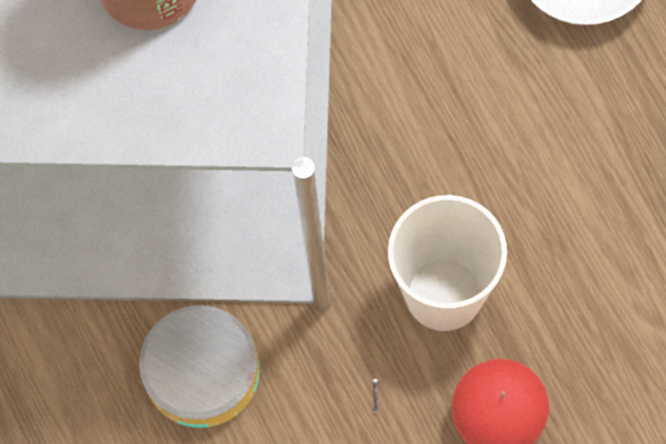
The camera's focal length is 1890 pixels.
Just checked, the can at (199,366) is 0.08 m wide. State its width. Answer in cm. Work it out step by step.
True size = 8.0 cm (as stated)
No estimate is needed, so the answer is 8.0 cm.
